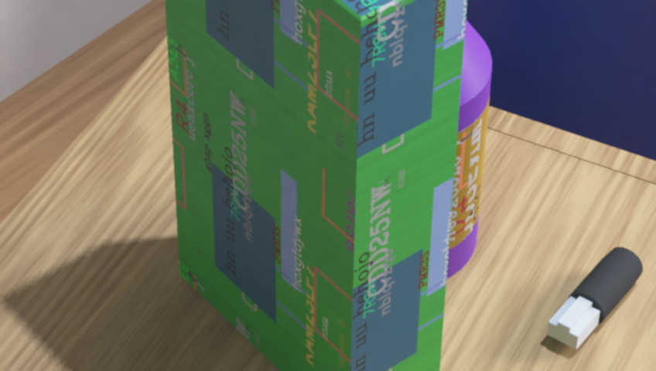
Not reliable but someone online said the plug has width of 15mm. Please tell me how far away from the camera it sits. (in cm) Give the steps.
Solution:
True size ≈ 1.4 cm
Opposite edges: (579, 284), (611, 311)
Size in pixels = sqrt((611 - 579)^2 + (311 - 284)^2) = 42 px
Focal length ≈ 2080 px
Distance = focal length * true size / size in pixels = 2080 * 1.4 / 42 = 69.3 cm
